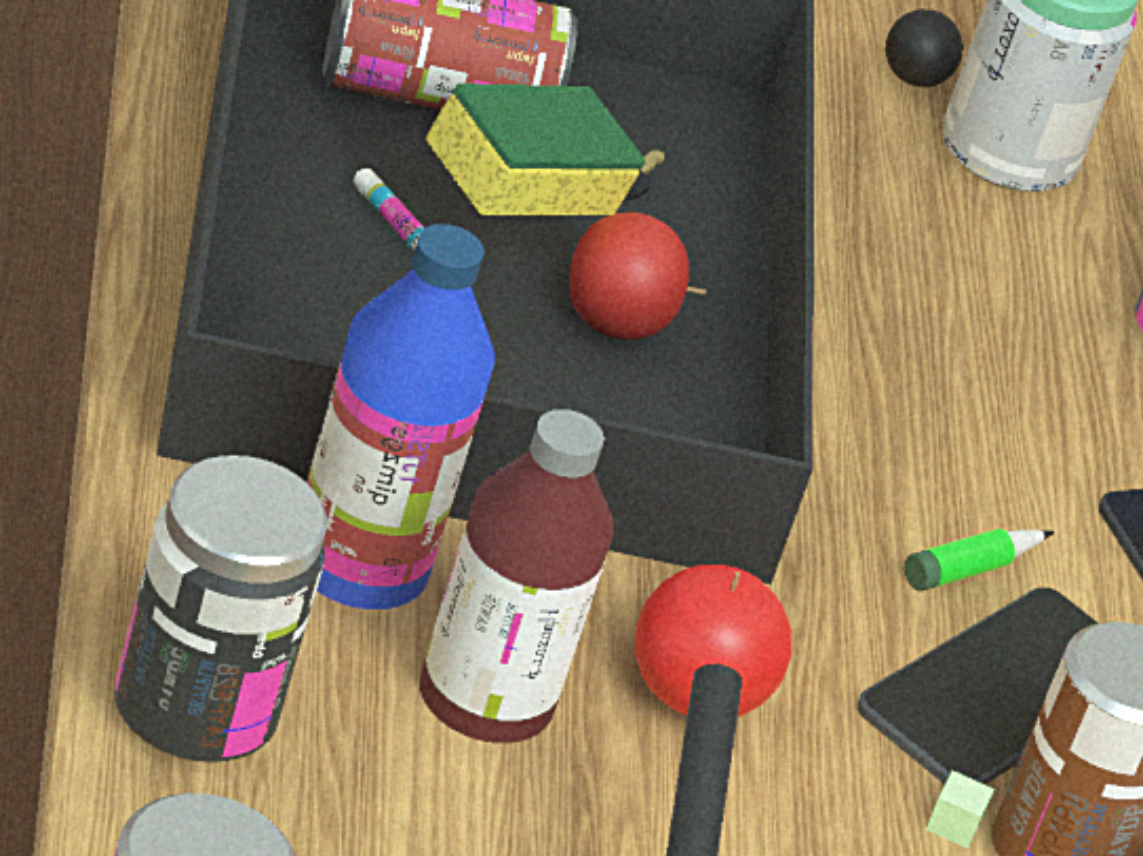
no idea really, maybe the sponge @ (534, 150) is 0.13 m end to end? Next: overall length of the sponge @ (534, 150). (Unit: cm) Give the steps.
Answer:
Distance ≈ 247.3 cm
Edge pixels: (433, 149), (635, 149)
Size in the image = 635 − 433 = 202 px
Focal length ≈ 5020 px
Actual size = distance × size in the image / focal length = 247.3 × 202 / 5020 = 10.0 cm
